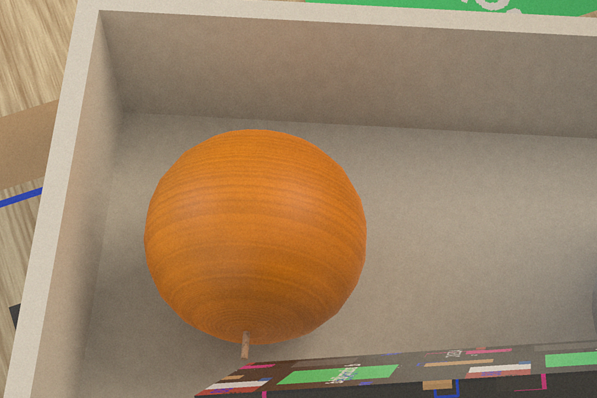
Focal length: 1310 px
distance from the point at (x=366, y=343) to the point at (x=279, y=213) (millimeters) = 86
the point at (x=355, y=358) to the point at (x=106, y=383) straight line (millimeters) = 127
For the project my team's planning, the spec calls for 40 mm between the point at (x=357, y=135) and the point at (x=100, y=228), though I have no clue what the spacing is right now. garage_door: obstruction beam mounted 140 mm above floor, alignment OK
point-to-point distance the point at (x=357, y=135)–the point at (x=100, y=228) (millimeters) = 114
